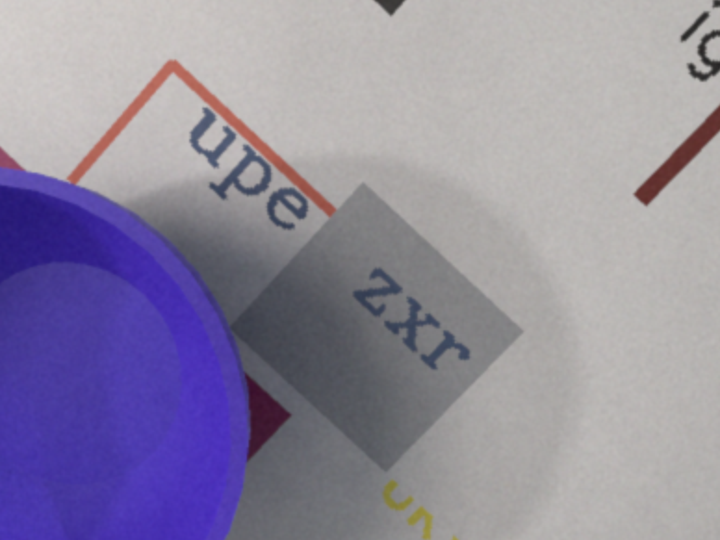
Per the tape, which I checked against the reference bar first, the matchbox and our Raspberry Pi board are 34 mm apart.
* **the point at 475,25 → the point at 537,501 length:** 97 mm.
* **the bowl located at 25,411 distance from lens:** 216 mm.
